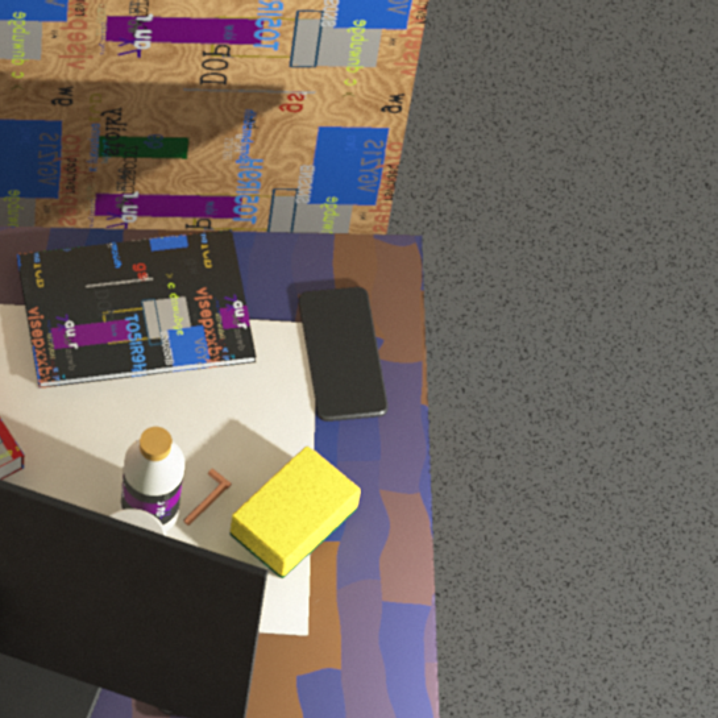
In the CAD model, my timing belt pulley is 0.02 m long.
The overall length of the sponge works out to 0.11 m.
